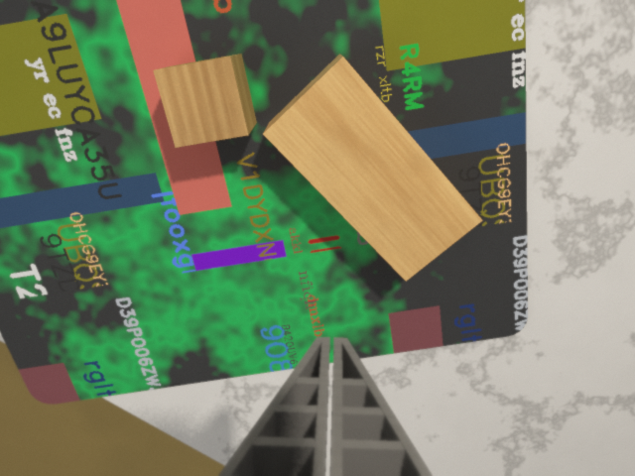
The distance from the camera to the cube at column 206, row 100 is 19.8cm.
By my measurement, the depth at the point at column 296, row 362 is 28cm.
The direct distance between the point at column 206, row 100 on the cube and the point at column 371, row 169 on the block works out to 7.2cm.
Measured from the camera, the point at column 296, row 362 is 28cm away.
